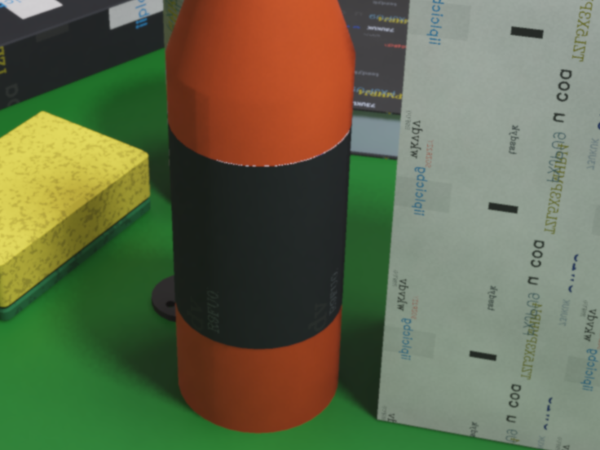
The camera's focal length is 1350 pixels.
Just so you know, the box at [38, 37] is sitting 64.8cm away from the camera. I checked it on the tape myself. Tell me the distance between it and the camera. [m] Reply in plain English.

From what you told me, 0.648 m.

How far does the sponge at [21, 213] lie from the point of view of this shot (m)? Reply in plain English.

The camera is 0.535 m from the sponge at [21, 213].

